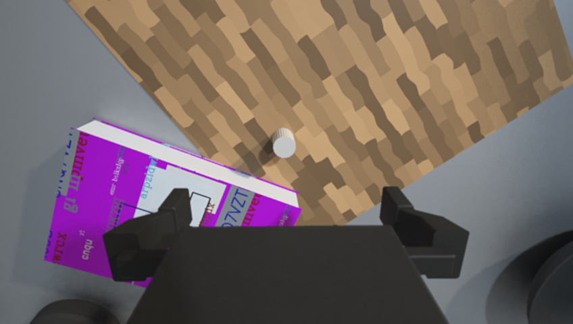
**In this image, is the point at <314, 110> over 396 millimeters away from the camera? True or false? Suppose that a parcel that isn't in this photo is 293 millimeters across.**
False

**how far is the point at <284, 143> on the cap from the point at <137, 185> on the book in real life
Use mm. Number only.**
118

